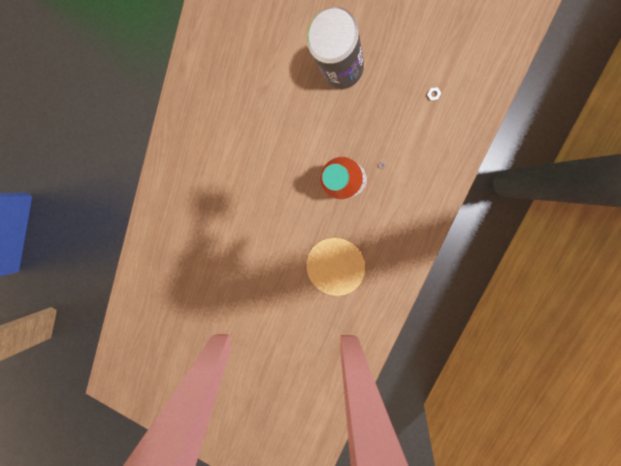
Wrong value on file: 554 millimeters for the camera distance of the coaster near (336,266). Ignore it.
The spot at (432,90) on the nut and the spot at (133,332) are 739 millimeters apart.
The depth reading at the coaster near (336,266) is 563 millimeters.
